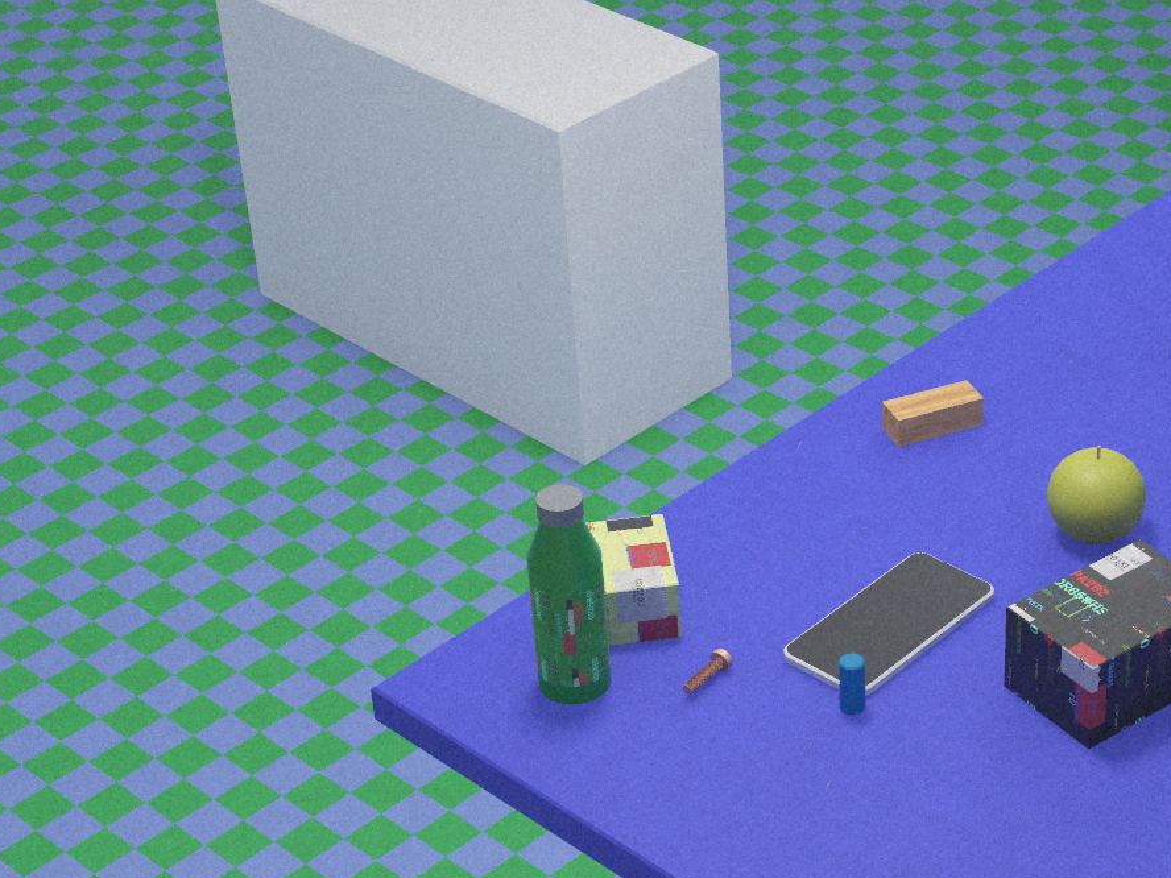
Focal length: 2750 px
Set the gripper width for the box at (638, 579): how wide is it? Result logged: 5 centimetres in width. 5 centimetres
